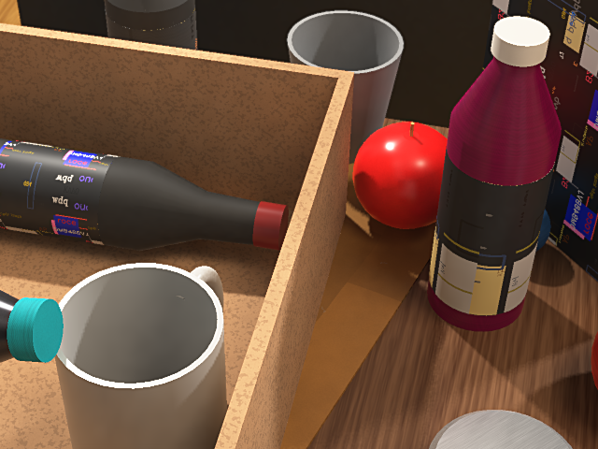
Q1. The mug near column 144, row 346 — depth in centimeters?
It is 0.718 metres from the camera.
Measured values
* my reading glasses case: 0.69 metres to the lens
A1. 71.8

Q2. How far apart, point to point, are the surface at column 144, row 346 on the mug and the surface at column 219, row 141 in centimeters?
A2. 21.7

